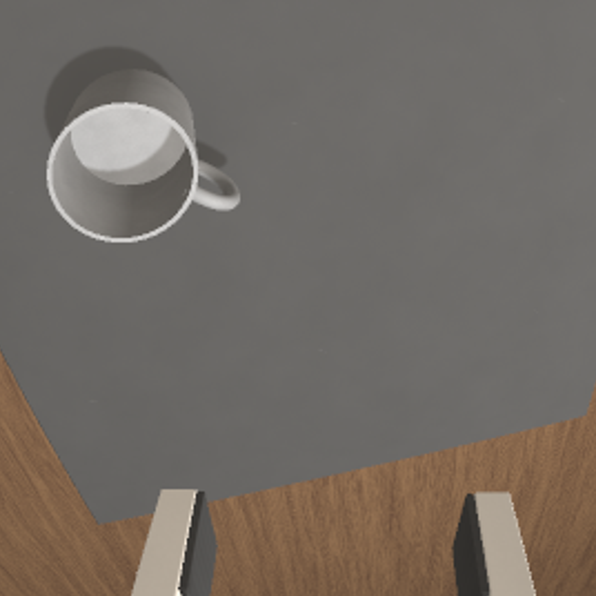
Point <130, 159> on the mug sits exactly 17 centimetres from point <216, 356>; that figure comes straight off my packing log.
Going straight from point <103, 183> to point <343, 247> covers 17 centimetres.
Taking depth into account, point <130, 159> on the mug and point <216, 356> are 17 centimetres apart.
